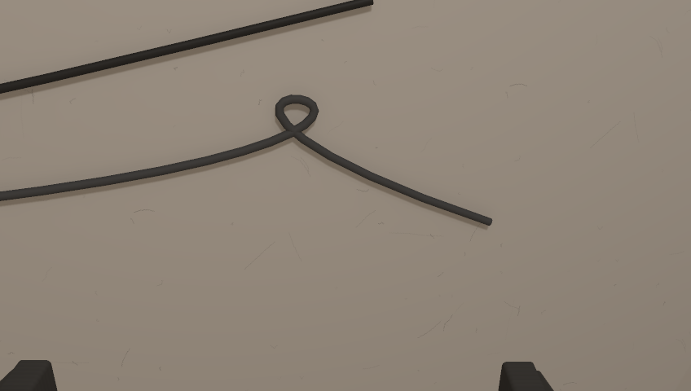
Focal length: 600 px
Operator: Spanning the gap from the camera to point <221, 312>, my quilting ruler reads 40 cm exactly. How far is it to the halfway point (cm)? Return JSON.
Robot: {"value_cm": 20}
